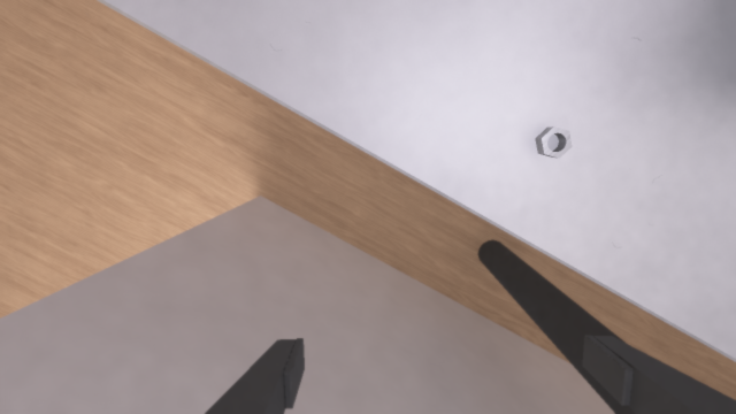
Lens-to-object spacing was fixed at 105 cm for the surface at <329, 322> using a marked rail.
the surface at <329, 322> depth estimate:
105 cm.
